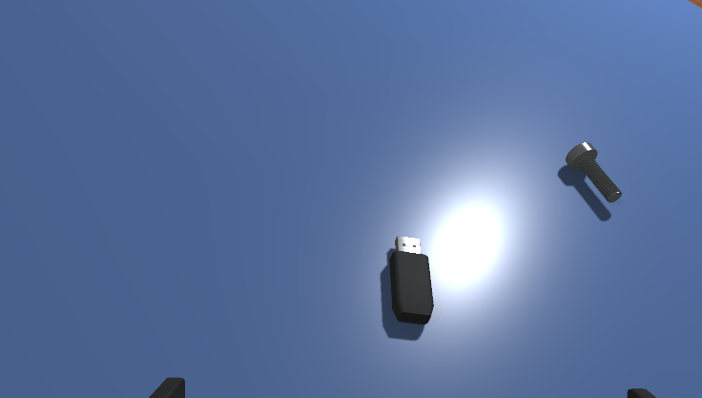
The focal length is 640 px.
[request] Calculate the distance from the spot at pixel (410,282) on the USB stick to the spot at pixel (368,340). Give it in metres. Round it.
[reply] 0.03
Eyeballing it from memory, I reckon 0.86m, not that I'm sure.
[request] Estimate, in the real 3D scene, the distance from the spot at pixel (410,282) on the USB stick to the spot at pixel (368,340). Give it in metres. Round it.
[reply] 0.03
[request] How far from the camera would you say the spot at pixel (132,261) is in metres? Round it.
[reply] 0.29
